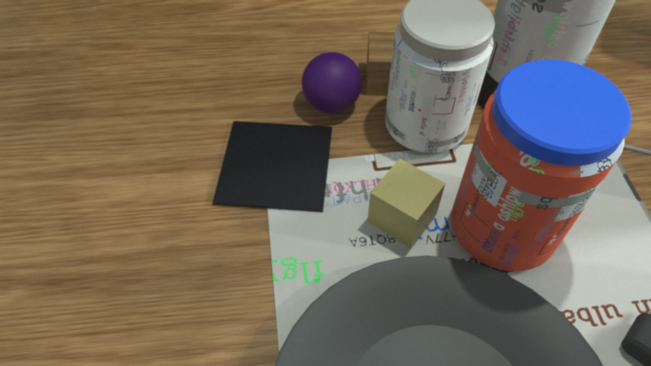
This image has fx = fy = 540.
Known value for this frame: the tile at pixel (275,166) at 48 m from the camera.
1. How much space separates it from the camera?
It looks closer to 48.2 cm, so I'd double-check that 48 m.
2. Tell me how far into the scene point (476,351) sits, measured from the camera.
38.2 cm
